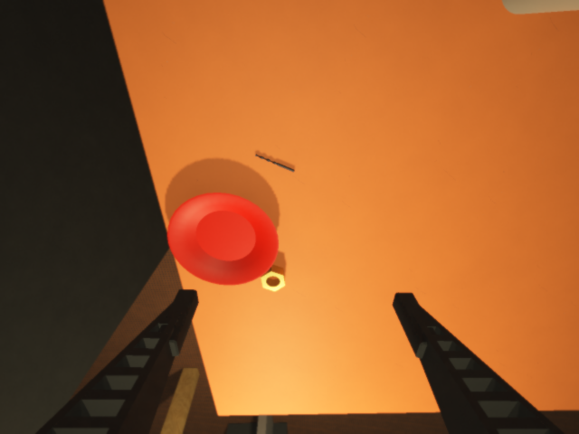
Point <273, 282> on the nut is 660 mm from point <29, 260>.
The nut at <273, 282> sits 525 mm from the camera.
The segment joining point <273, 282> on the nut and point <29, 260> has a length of 660 mm.
